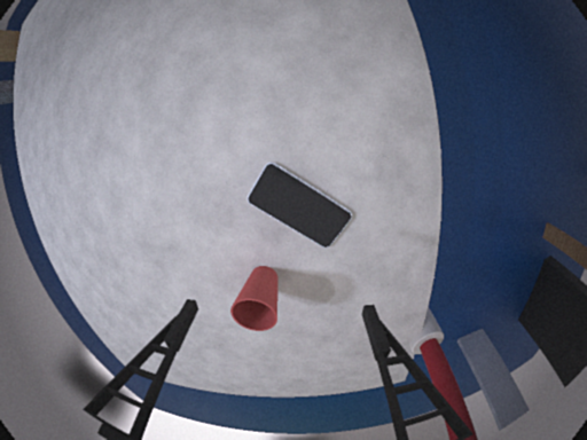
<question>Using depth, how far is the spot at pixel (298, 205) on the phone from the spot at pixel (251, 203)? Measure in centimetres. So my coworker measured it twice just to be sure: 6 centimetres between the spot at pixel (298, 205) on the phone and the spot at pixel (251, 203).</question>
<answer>6 centimetres</answer>
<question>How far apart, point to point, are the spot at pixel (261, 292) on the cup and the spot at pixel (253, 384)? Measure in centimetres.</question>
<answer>I get 42.6 centimetres.</answer>
